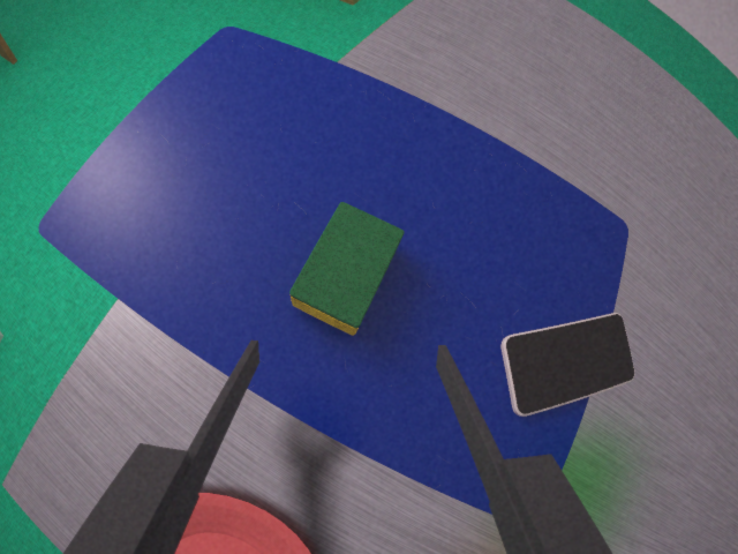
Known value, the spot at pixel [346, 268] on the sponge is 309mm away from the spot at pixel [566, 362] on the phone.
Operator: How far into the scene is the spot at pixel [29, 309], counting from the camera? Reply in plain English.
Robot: It's 1471mm away.
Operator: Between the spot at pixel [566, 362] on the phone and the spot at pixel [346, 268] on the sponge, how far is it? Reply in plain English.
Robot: It comes to 309mm.
